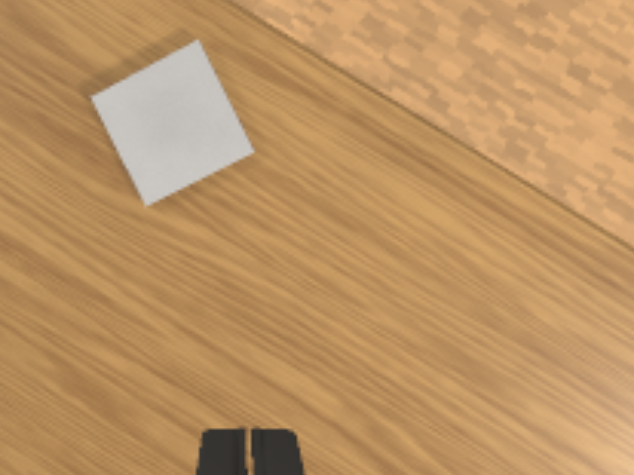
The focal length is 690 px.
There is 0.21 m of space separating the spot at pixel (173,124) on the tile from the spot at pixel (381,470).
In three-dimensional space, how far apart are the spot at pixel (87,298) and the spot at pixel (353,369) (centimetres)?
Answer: 14.5 centimetres.
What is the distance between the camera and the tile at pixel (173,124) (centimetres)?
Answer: 33.4 centimetres.
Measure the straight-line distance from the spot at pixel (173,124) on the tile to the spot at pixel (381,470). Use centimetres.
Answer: 21 centimetres.
